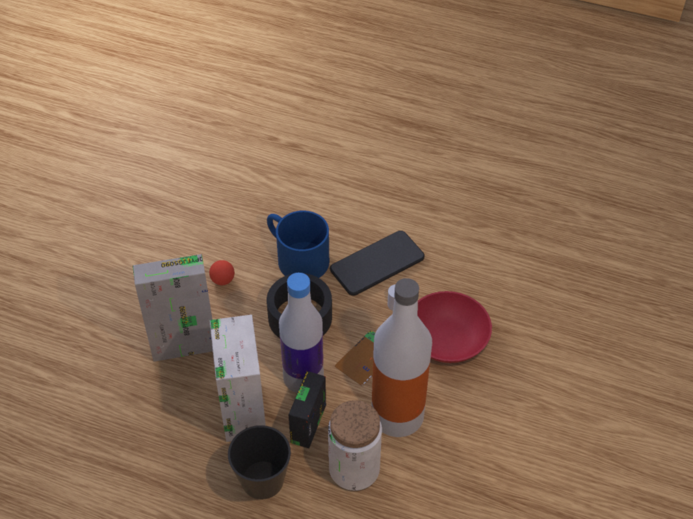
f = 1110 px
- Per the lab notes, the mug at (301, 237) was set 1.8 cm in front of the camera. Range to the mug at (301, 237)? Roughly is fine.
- About 1.8 metres, going by the photo. Is 1.8 cm a typo?
